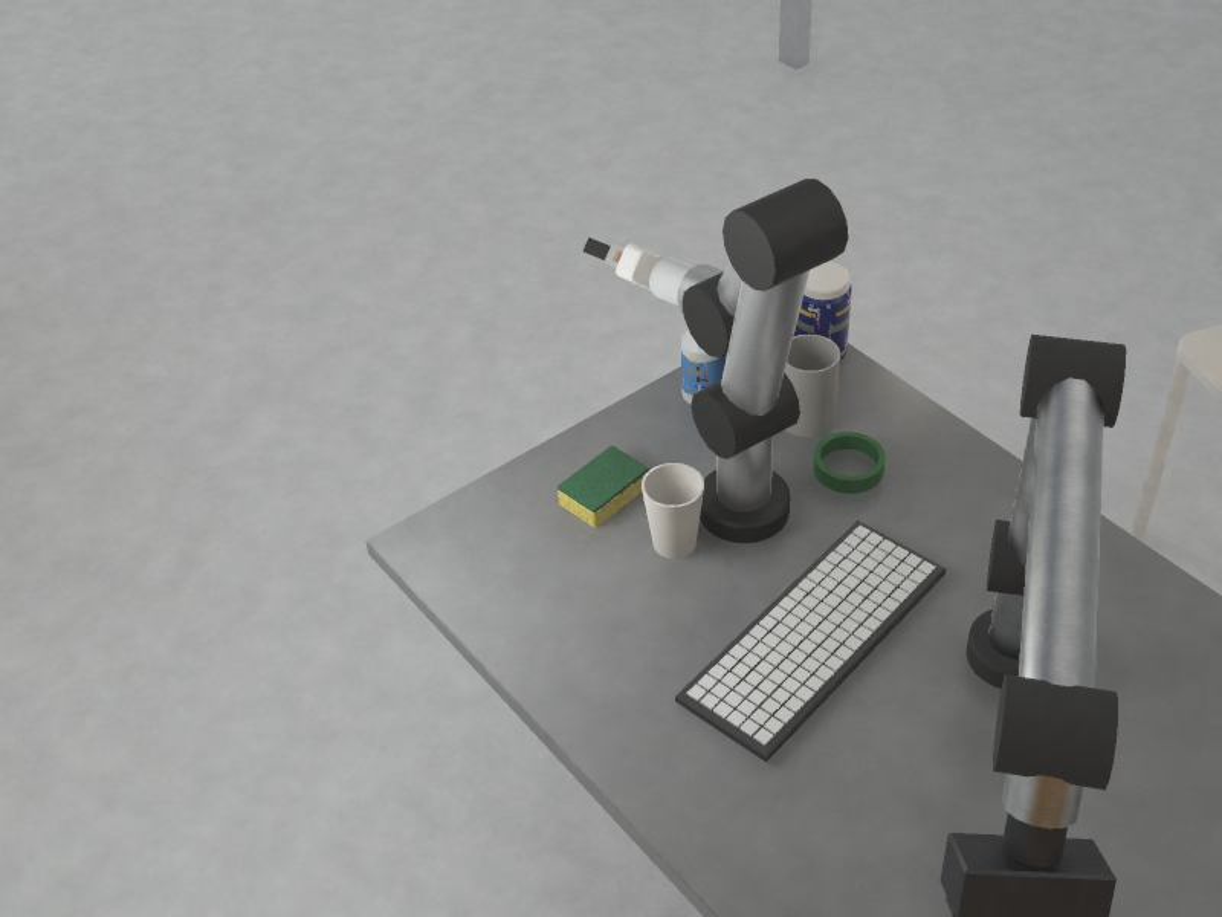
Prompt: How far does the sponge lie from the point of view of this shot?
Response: 1.94 m.

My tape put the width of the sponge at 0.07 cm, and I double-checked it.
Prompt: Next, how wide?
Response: Roughly 0.07 m. The 0.07 cm figure must have the wrong number or unit.

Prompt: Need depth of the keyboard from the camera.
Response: 1.77 m.

